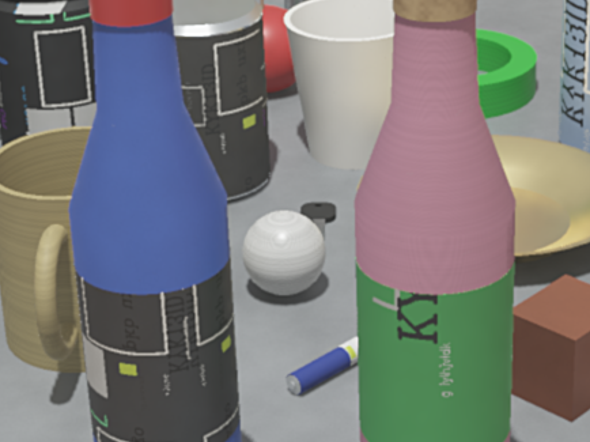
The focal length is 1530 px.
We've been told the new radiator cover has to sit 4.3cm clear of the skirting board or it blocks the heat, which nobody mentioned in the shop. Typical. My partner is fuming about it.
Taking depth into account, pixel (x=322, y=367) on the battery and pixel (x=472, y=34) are 22.7cm apart.
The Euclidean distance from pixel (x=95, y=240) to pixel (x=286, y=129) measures 42.9cm.
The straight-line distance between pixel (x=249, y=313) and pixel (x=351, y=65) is 18.1cm.
